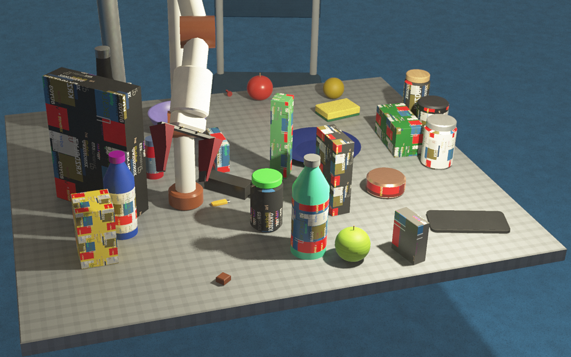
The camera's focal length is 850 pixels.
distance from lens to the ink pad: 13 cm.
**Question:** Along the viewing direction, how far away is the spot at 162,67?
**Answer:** approximately 477 cm

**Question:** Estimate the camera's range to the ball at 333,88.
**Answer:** approximately 224 cm

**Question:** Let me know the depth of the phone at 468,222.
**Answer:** approximately 173 cm

